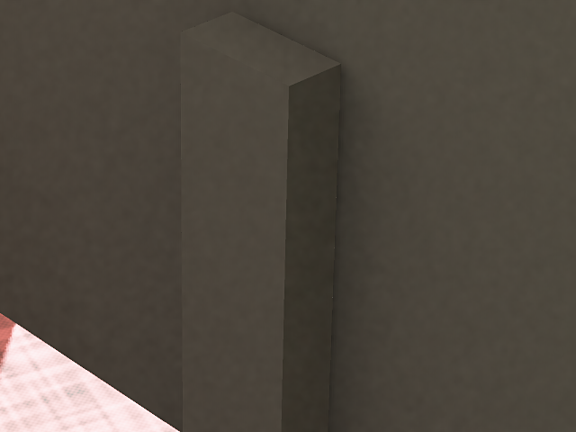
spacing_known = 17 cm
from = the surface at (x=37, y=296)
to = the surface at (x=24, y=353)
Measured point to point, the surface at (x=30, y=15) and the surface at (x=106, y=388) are 30 cm apart.
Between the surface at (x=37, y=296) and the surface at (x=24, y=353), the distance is 17 cm.
